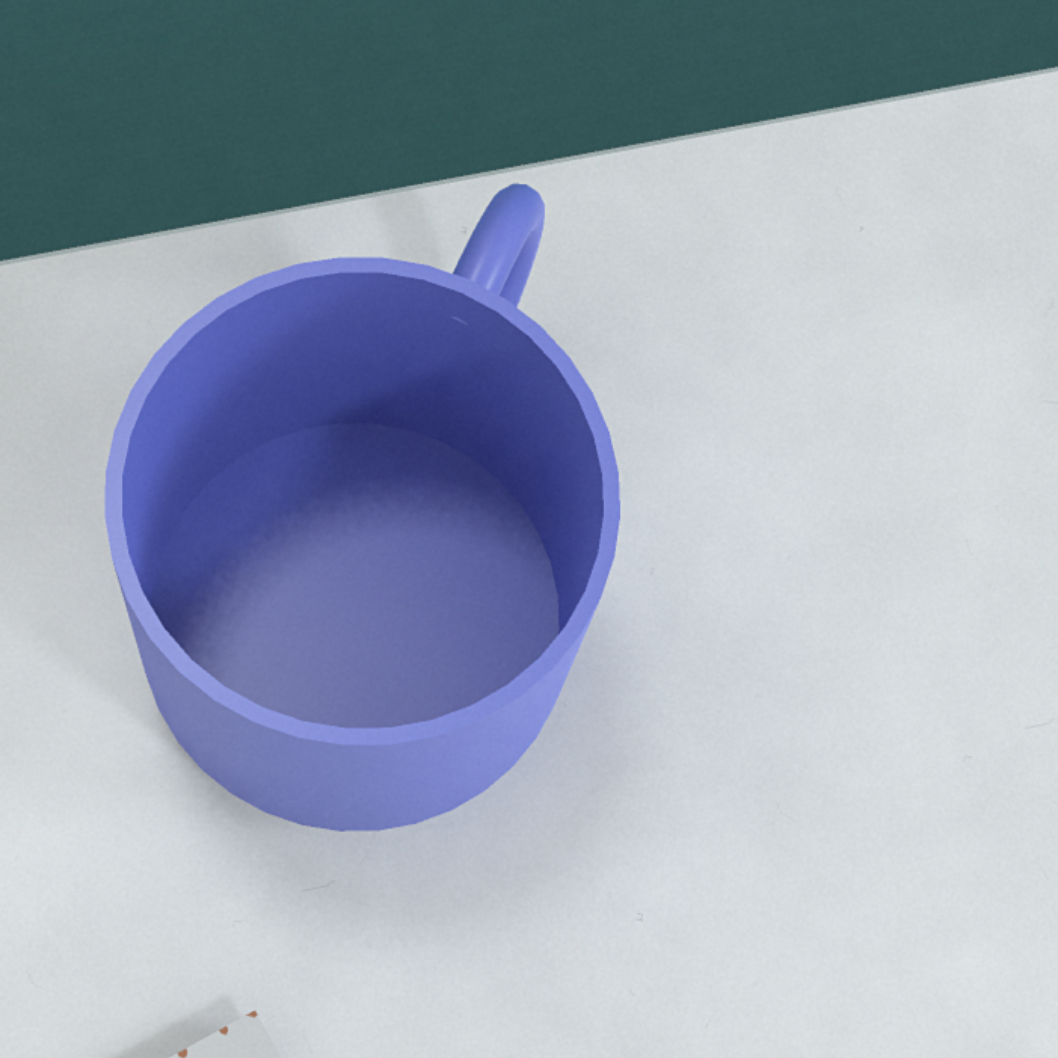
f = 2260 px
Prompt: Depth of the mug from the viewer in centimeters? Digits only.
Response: 48.2

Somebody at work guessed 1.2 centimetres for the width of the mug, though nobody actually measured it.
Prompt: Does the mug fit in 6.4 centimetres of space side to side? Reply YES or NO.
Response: NO

